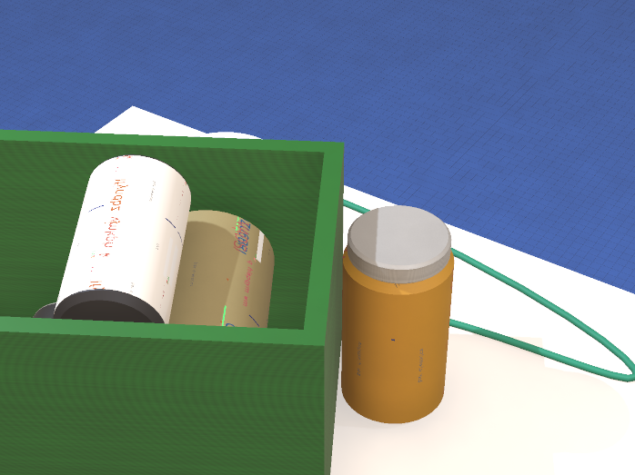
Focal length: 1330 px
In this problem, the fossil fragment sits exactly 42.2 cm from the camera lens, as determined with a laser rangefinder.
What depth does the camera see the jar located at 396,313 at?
84.6 cm
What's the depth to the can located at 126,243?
77.7 cm
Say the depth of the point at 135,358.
74.4 cm
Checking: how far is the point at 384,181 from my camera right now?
244.2 cm
